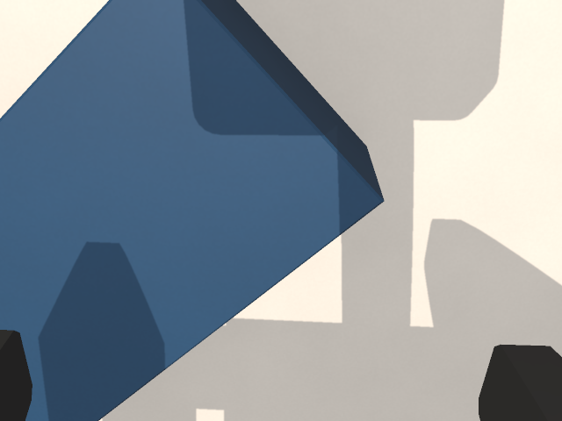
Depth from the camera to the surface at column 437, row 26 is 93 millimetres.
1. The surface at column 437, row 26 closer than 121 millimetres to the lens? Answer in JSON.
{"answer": true}
